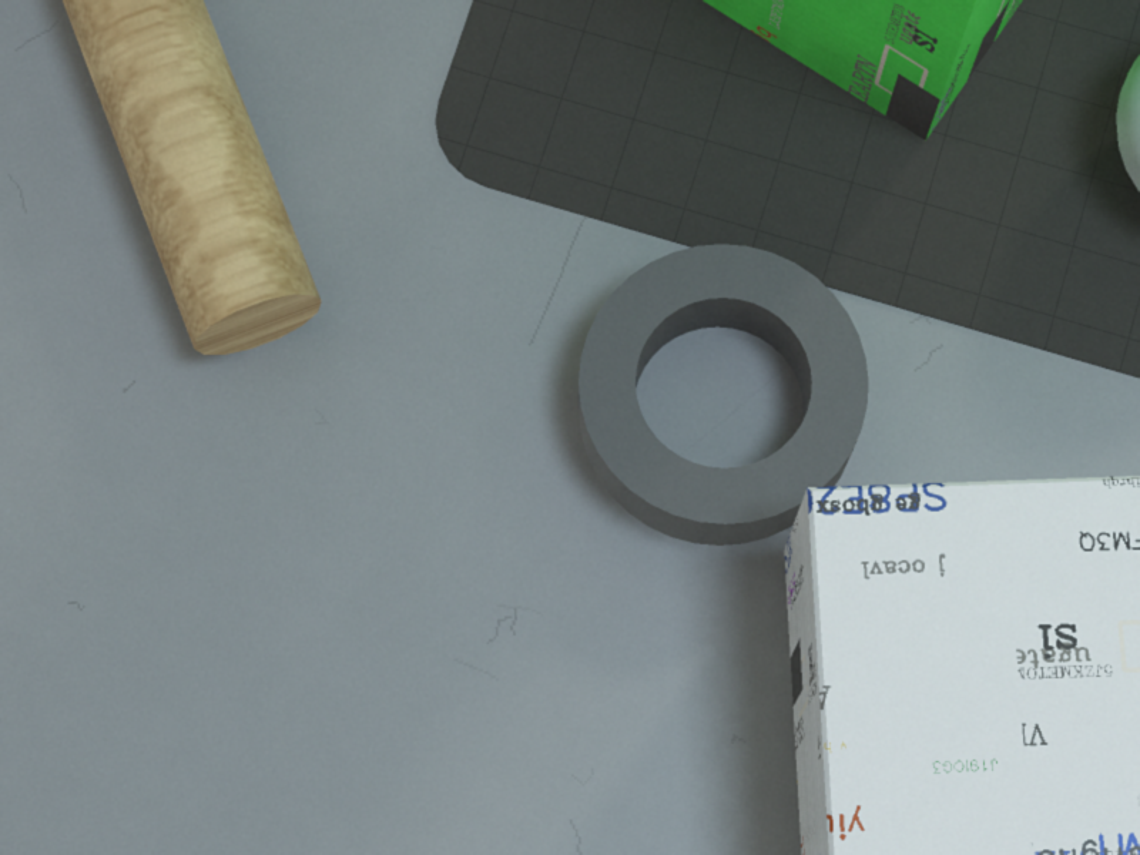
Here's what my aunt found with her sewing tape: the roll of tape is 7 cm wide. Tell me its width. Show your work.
Physical size ≈ 7.0 cm (your figure)
Answer: 7.0 cm
